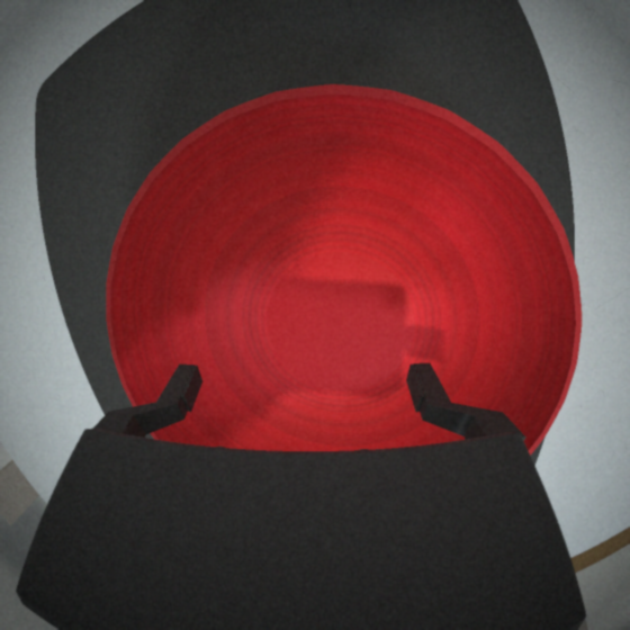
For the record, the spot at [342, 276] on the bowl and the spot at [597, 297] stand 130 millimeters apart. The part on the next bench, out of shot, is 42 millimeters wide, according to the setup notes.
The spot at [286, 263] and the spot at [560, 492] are 250 millimeters apart.
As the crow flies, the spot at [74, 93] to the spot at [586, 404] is 364 millimeters.
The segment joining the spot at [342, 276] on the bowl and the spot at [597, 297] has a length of 130 millimeters.
